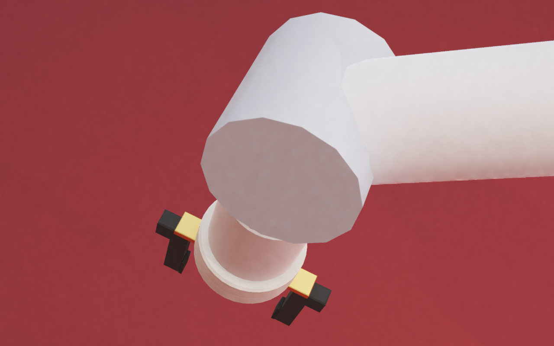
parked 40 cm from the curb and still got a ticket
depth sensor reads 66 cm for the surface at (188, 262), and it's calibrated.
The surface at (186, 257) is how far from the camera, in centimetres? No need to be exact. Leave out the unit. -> 51
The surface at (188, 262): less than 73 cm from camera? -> Yes
